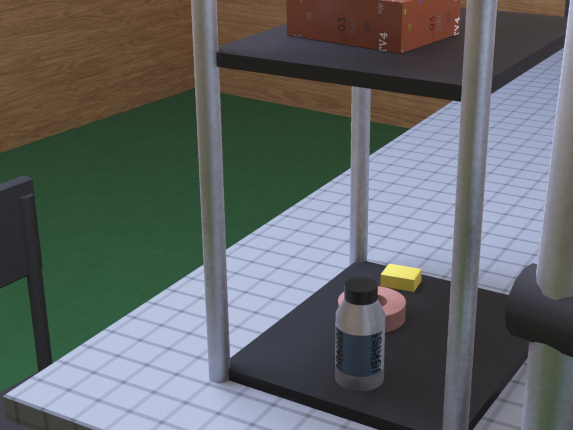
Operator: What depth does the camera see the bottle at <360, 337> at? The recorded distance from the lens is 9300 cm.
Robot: It looks closer to 88.7 cm, so I'd double-check that 9300 cm.
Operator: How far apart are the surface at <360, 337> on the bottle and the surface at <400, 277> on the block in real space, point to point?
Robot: Around 21.4 cm
